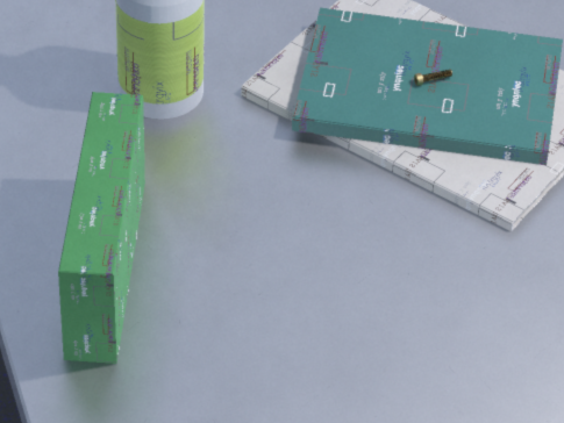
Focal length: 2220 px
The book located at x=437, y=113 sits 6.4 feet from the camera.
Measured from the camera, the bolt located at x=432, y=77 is 6.5 feet away.
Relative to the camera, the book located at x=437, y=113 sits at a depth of 6.4 feet.
